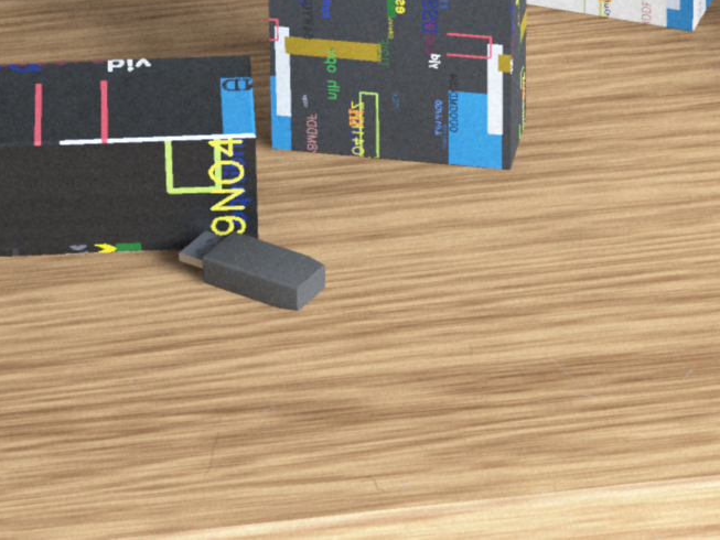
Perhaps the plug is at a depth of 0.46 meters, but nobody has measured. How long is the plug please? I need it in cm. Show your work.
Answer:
Depth ≈ 126.3 cm
Opposite edges: (188, 246), (319, 290)
Apparent span = √((319 - 188)² + (290 - 246)²) = 138 px
Focal length ≈ 4390 px
True span = depth × apparent span / focal length = 126.3 × 138 / 4390 = 4.0 cm
